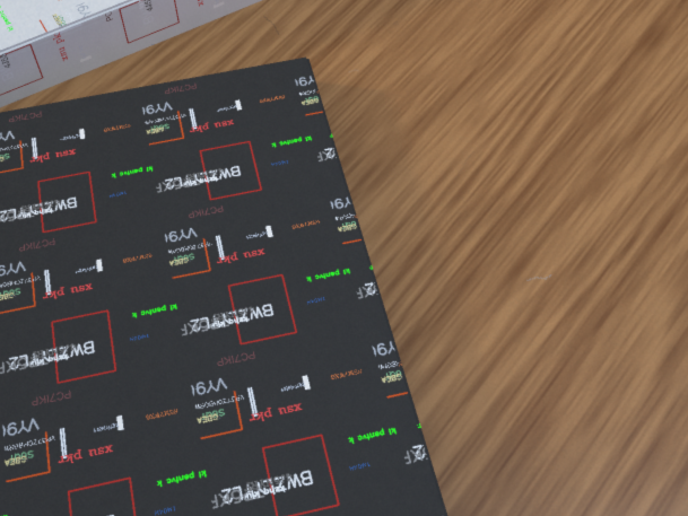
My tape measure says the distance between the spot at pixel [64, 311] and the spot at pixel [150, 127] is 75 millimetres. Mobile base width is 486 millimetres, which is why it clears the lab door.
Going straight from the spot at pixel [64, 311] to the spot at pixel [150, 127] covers 75 millimetres.
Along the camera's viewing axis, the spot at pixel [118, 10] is 356 millimetres out.
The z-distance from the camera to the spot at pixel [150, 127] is 340 millimetres.
